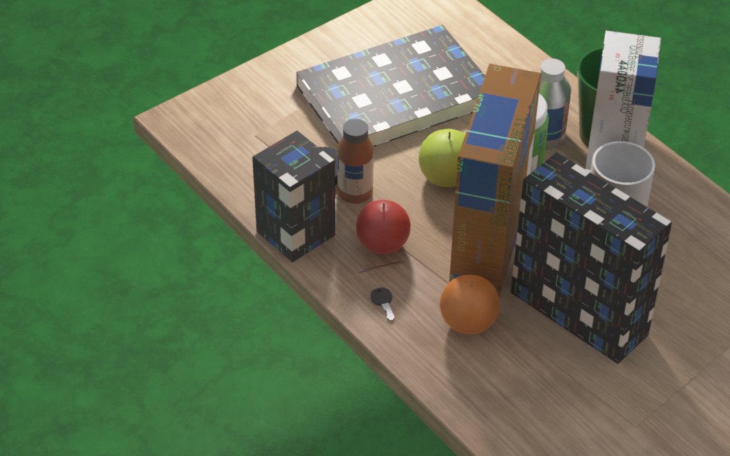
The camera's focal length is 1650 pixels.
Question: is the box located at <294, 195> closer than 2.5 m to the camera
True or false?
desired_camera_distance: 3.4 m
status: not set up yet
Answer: True.

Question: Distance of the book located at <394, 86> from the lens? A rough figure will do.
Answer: Close to 2.1 m.

